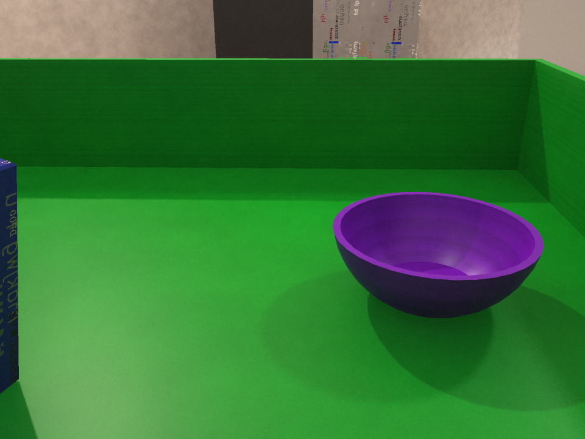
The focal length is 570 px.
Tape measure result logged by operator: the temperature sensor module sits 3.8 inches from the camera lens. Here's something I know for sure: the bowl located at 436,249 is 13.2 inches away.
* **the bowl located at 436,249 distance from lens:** 13.2 inches
